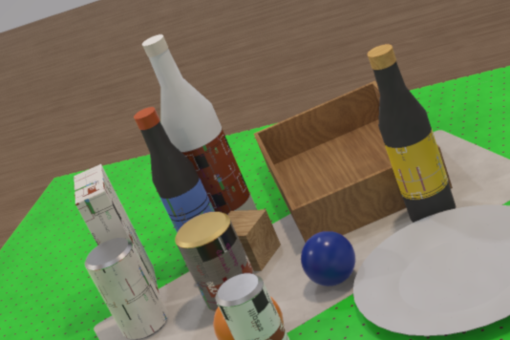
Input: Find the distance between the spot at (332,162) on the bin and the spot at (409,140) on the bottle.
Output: 301 millimetres
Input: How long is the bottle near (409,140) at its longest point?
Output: 222 millimetres
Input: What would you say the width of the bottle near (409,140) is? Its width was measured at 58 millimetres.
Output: 58 millimetres
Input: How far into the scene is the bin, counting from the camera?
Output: 1427 millimetres
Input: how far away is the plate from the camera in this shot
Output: 1082 millimetres
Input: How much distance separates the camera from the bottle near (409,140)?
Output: 1129 millimetres
